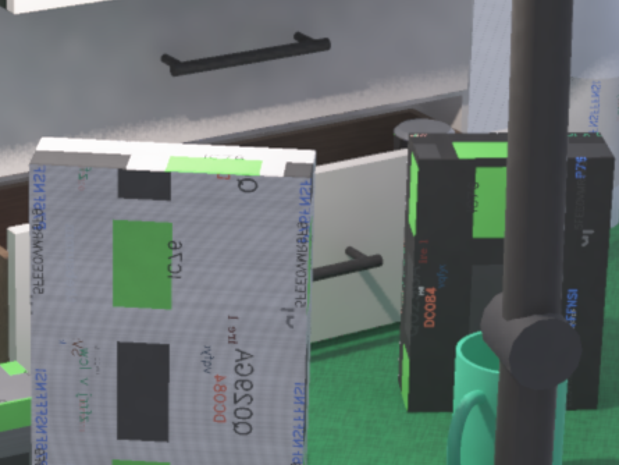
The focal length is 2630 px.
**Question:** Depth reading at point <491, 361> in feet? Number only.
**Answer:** 6.4

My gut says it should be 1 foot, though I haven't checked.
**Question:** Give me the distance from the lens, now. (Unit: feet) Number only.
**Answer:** 6.4

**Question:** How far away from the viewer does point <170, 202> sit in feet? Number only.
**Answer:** 5.8

